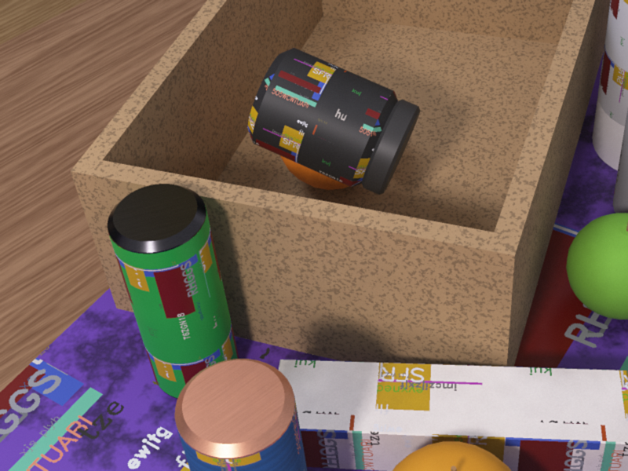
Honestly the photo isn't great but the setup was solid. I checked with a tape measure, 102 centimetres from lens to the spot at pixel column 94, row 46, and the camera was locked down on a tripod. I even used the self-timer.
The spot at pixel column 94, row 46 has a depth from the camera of 102 centimetres.
